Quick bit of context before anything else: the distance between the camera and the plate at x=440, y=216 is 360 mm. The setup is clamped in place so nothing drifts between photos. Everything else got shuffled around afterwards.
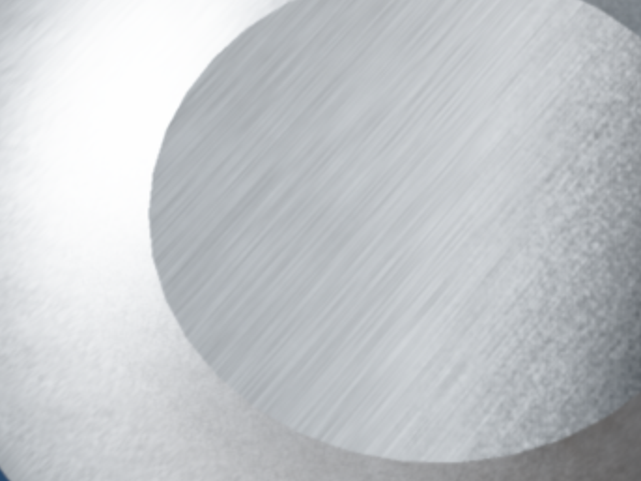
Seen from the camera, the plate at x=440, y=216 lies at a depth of 360 mm.
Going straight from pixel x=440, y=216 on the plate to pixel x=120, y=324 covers 53 mm.
